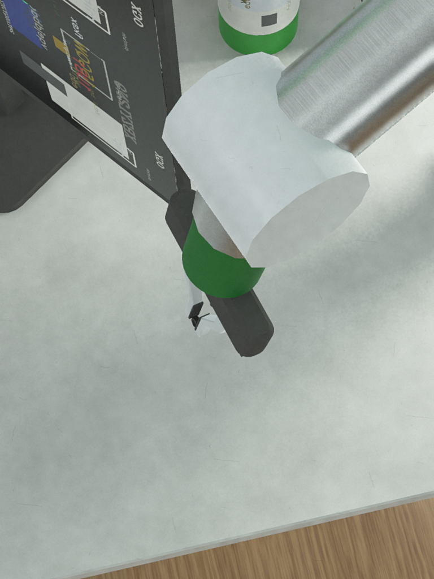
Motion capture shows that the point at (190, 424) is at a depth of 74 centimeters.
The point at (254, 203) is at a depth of 45.8 centimeters.
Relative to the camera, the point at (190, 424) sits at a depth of 74 centimeters.
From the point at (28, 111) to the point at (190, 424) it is 27.9 centimeters.
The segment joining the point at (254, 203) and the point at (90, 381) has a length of 33 centimeters.
